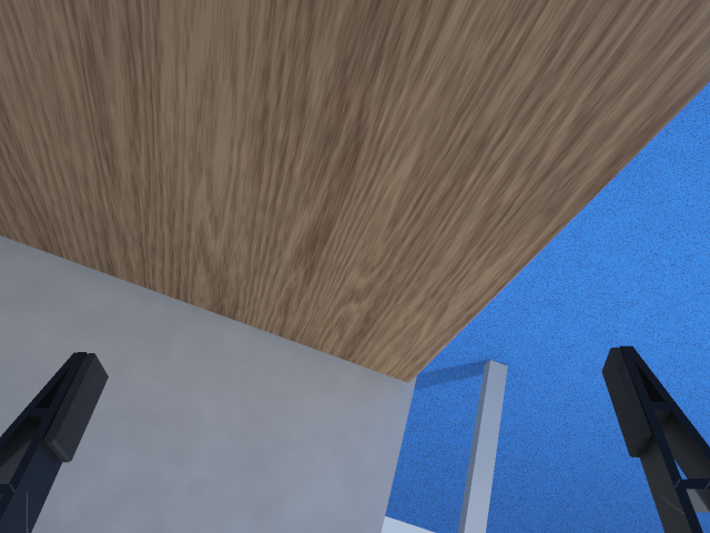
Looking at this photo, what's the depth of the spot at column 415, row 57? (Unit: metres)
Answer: about 0.349 metres
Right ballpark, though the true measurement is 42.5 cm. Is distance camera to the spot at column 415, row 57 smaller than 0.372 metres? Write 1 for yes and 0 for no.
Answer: 0
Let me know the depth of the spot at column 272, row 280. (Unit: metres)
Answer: about 0.756 metres
